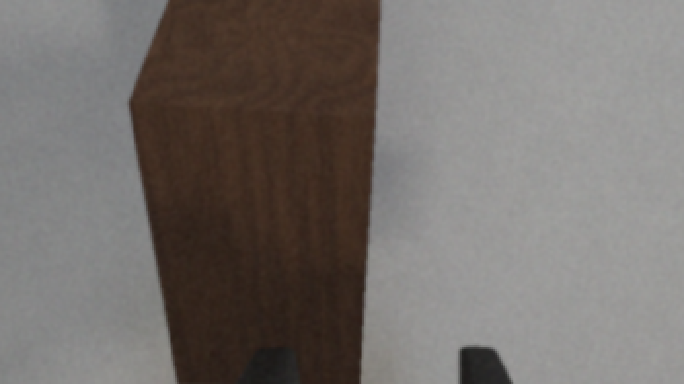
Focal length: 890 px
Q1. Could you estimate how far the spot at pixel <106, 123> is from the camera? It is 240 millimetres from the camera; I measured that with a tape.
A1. The answer is 240 millimetres.

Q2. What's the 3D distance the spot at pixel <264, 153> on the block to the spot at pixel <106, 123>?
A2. 95 millimetres

